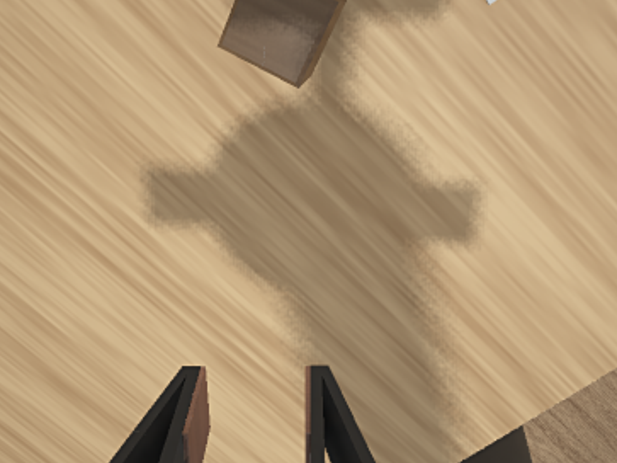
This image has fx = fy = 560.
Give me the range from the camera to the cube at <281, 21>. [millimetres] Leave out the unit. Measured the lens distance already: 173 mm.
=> 173
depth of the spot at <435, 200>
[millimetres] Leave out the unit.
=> 220
